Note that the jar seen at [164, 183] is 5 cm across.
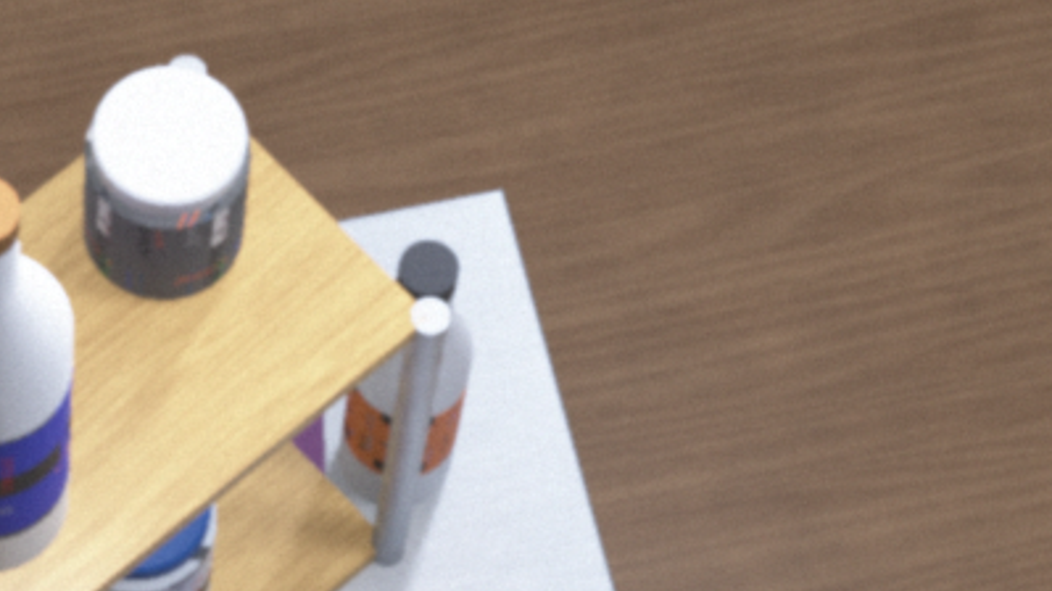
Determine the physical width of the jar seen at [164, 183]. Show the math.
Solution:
Physical span ≈ 5.0 cm (as stated)
No estimate is needed, so the answer is 5.0 cm.
